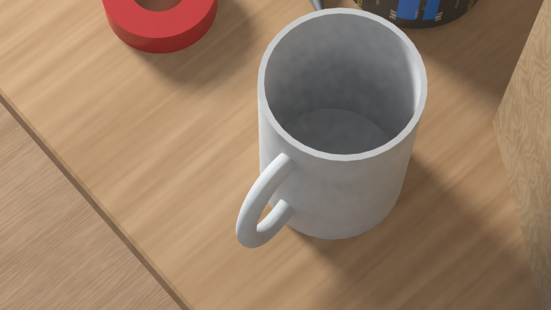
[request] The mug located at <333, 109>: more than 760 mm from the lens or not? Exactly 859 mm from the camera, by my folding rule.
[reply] yes
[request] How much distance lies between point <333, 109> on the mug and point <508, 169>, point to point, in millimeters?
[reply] 133 mm
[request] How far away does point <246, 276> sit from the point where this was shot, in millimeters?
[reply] The depth is 816 mm.
